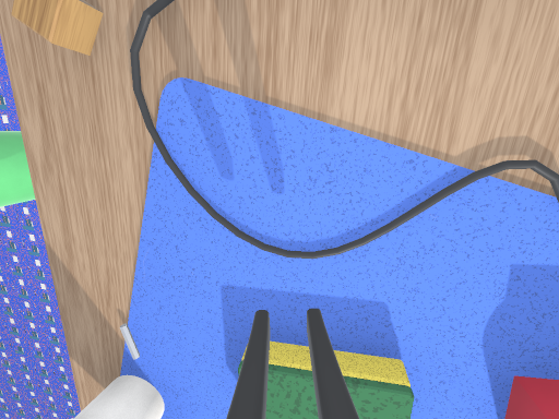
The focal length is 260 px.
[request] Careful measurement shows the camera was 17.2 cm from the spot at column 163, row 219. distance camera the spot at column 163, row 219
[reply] 17.2 cm
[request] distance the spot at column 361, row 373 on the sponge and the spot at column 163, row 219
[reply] 15.6 cm
